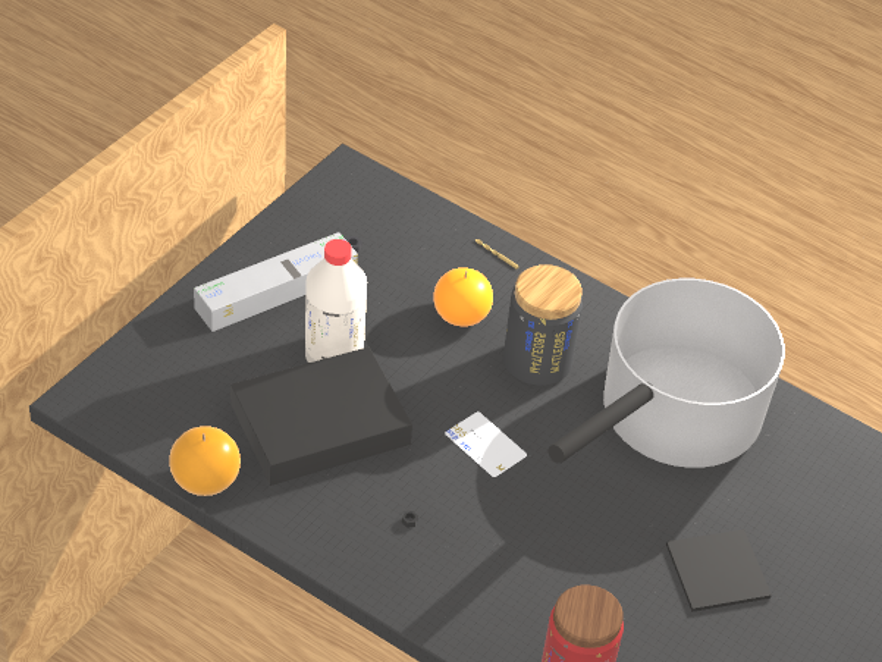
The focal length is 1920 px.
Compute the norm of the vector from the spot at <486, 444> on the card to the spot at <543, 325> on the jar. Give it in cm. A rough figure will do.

15 cm

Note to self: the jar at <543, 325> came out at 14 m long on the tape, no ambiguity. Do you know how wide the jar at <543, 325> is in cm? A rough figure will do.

8 cm

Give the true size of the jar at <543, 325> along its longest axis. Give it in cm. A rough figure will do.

Roughly 14 cm. The 14 m figure must have the wrong number or unit.

